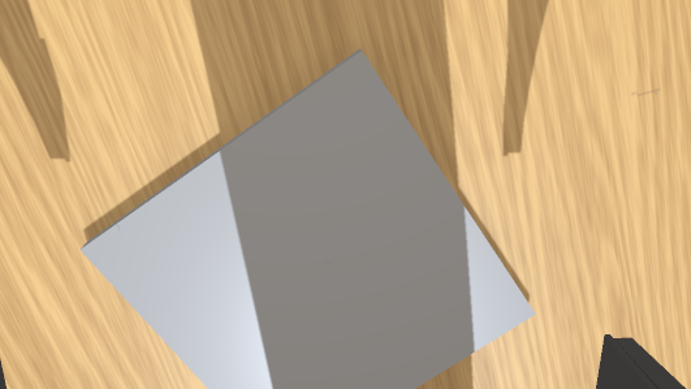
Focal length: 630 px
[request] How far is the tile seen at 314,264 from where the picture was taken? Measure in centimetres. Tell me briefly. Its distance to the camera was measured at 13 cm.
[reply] The z-distance from the camera to the tile seen at 314,264 is 13 cm.
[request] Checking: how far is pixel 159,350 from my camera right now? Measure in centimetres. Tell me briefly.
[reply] Along the camera's viewing axis, pixel 159,350 is 13.9 cm out.
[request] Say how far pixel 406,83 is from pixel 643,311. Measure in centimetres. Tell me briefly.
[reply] Measured point to point, pixel 406,83 and pixel 643,311 are 7.6 cm apart.
